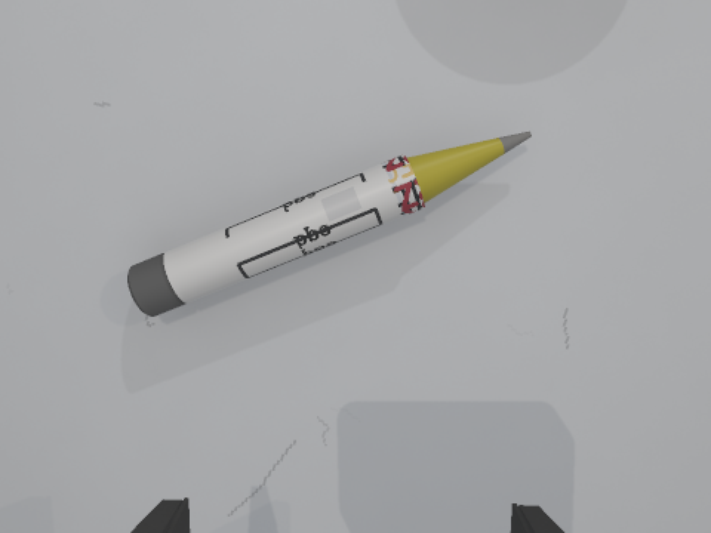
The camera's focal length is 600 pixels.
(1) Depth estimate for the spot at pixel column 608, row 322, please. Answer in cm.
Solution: 17.1
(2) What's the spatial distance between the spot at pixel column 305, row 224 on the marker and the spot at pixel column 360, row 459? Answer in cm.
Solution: 7.3
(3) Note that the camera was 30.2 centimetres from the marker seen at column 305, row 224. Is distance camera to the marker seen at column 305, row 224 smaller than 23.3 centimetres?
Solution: no
